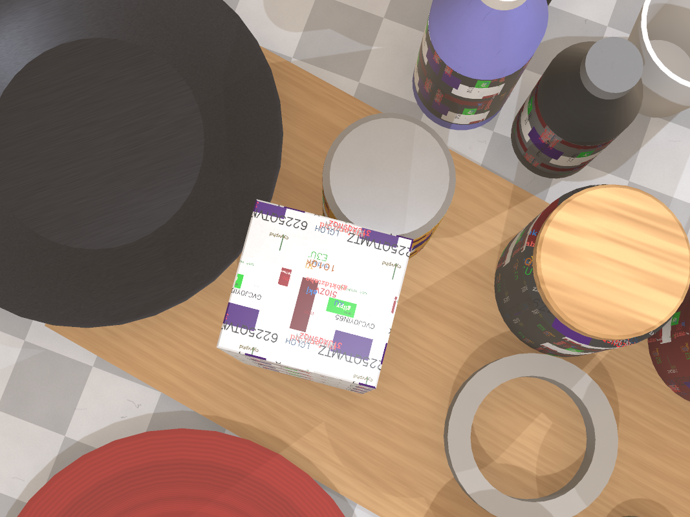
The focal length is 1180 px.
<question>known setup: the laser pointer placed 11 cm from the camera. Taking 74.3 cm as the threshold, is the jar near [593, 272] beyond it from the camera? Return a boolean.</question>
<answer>false</answer>
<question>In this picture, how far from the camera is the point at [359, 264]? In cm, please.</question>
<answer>55.3 cm from the camera.</answer>
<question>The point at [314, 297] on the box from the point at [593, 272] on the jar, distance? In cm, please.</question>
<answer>Roughly 15.9 cm.</answer>
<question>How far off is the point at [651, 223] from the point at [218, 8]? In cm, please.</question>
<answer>About 30.9 cm.</answer>
